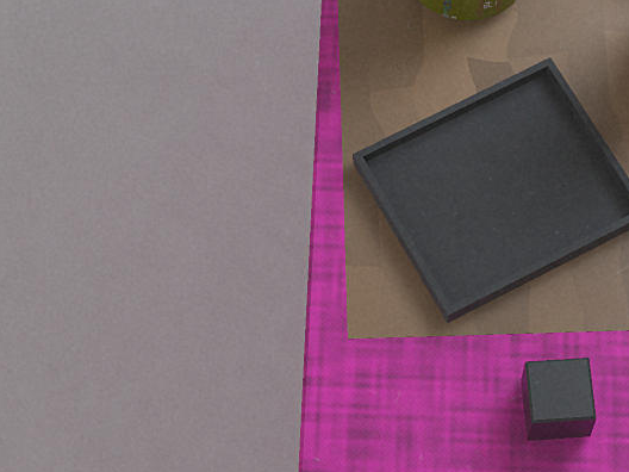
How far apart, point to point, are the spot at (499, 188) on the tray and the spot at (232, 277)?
around 76.2 cm
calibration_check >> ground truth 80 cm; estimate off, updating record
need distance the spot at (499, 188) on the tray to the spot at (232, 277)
80 cm
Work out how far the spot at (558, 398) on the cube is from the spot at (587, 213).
around 11.5 cm
